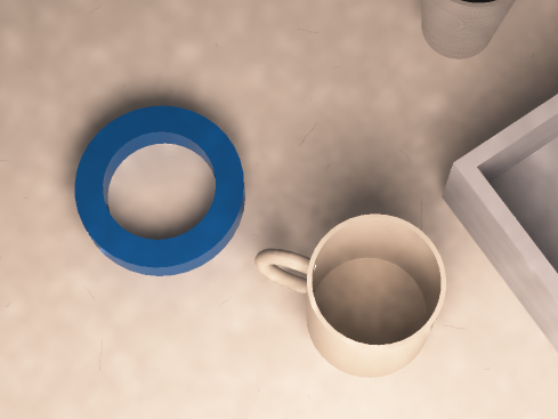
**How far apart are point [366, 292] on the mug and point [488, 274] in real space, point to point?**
The direct distance between point [366, 292] on the mug and point [488, 274] works out to 84mm.

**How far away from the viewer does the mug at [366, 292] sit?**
Along the camera's viewing axis, the mug at [366, 292] is 898mm out.

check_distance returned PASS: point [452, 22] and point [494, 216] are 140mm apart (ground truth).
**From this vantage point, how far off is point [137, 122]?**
The z-distance from the camera to point [137, 122] is 948mm.

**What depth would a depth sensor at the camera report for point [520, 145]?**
The distance between the lens and point [520, 145] is 908mm.

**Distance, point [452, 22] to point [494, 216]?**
The direct distance between point [452, 22] and point [494, 216] works out to 140mm.

